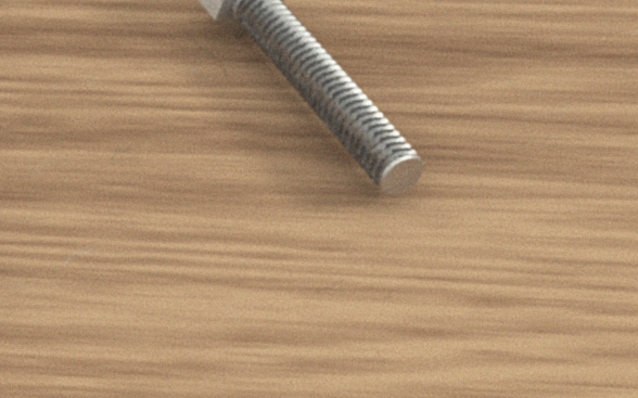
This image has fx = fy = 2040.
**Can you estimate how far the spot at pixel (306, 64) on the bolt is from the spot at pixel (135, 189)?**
3.4cm

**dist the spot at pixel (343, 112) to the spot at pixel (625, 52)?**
5.1cm

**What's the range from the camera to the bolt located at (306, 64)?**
32.4cm

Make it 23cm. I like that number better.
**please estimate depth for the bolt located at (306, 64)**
32.4cm

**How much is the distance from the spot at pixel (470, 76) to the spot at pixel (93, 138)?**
6.2cm

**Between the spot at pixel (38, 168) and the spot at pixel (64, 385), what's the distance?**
4.4cm

